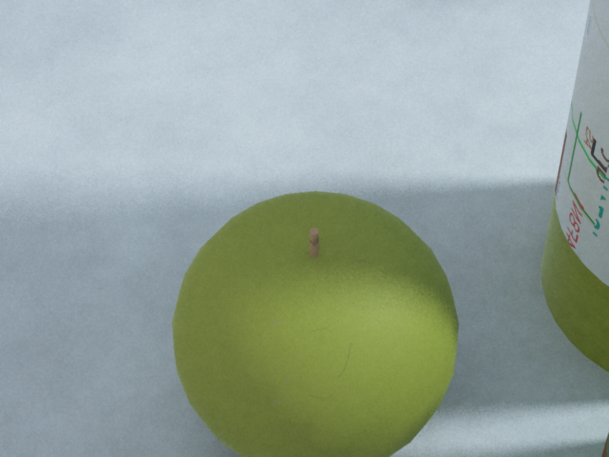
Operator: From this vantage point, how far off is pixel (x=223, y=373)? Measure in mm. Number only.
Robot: 408
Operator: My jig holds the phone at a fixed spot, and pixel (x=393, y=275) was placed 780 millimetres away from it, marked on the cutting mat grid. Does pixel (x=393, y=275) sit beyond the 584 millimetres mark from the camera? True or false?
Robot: true
